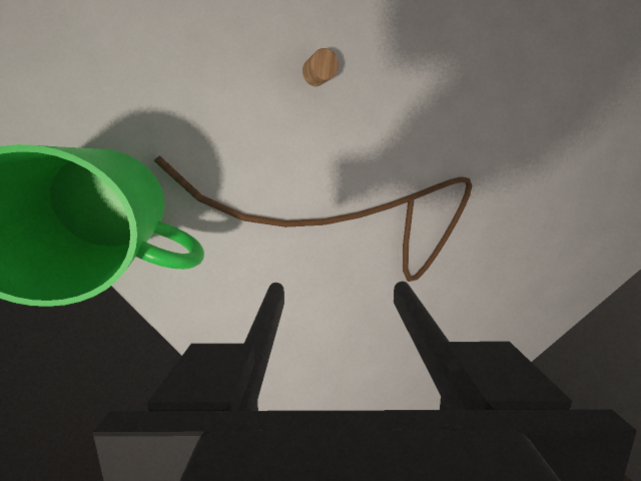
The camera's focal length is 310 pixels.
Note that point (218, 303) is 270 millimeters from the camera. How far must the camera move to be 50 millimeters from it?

220 millimeters

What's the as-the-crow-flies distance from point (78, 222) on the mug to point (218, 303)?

~118 millimeters

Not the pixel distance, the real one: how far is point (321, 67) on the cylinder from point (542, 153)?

~281 millimeters

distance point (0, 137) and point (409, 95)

~302 millimeters

